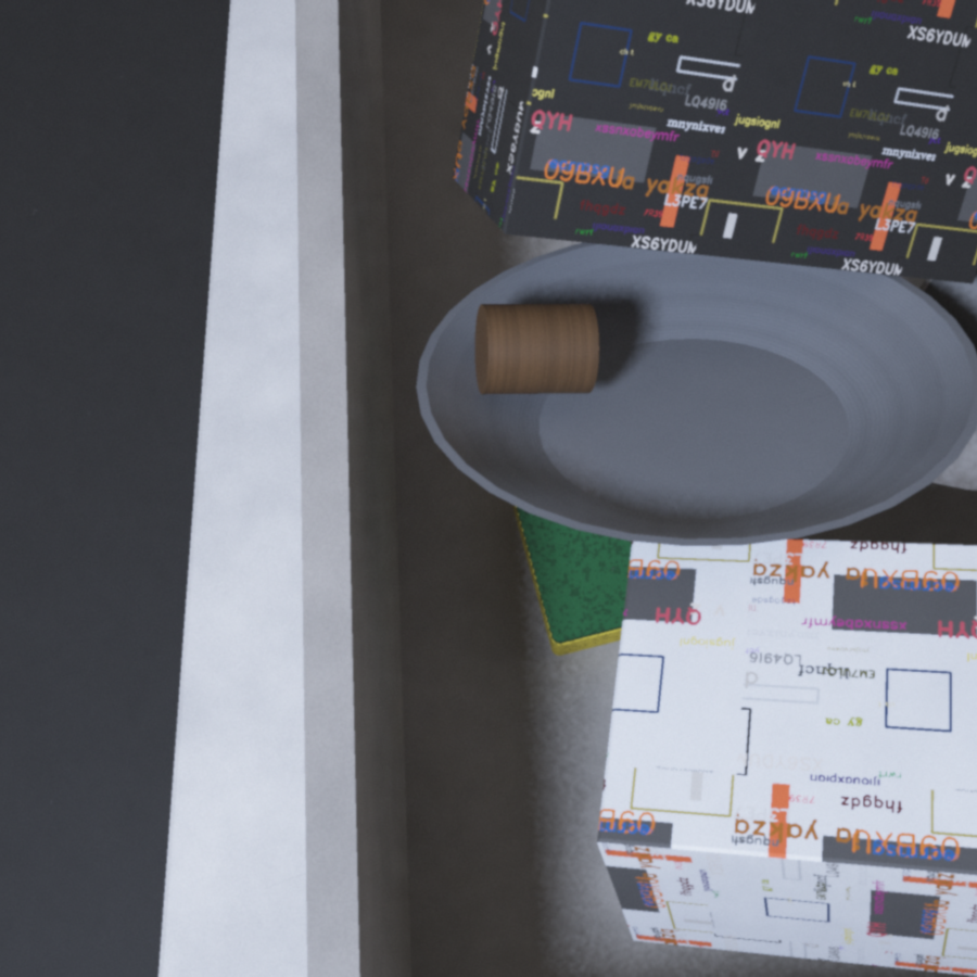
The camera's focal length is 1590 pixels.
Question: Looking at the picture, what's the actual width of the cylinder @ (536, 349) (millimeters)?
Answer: 27

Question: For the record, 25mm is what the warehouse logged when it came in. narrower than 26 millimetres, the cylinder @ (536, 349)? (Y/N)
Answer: Y

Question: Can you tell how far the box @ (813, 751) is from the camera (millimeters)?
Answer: 365

